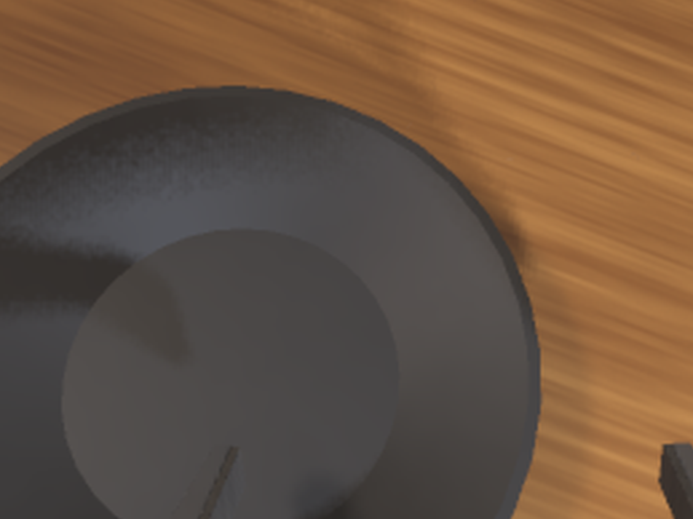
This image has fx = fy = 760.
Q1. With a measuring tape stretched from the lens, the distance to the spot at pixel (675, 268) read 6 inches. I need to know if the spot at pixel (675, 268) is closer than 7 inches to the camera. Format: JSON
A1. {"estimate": true}

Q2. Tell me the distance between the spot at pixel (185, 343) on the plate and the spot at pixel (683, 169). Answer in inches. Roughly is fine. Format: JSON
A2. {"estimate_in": 4}

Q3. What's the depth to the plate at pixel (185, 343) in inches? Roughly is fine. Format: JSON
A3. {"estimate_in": 6}

